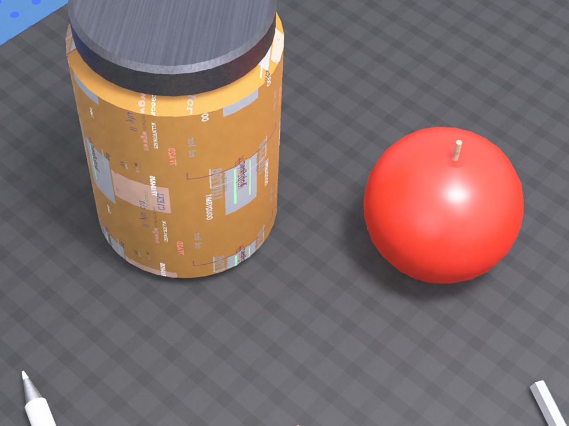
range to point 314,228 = 468 millimetres
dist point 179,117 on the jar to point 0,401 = 145 millimetres
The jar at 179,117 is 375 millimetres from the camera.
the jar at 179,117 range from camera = 375 millimetres
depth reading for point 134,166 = 403 millimetres
